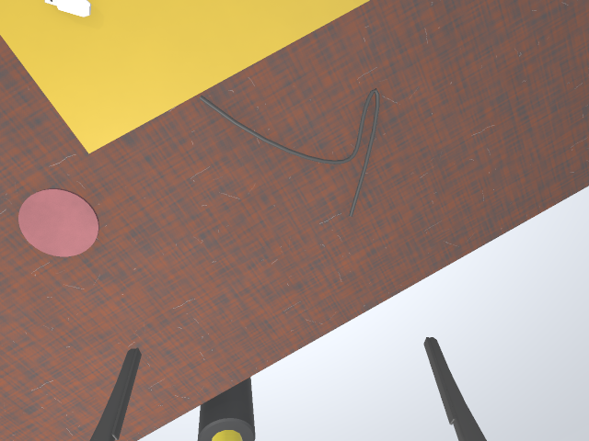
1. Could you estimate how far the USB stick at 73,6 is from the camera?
About 37.9 cm from the camera.
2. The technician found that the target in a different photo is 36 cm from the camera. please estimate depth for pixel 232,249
It's 51 cm away.
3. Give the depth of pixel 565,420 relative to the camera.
The depth is 200 cm.
